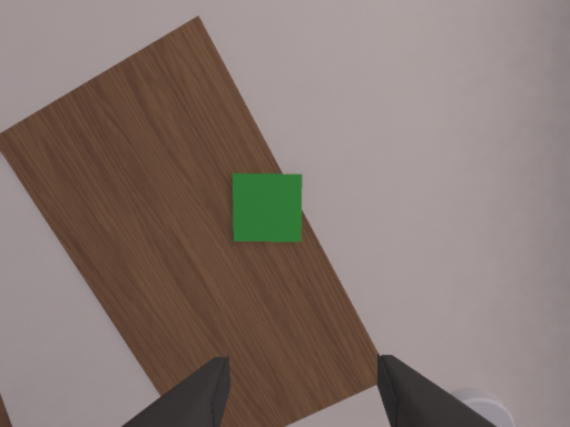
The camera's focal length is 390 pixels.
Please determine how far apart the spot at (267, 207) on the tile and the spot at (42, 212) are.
Around 10 inches
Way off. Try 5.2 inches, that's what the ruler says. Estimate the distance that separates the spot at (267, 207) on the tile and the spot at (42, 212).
5.2 inches
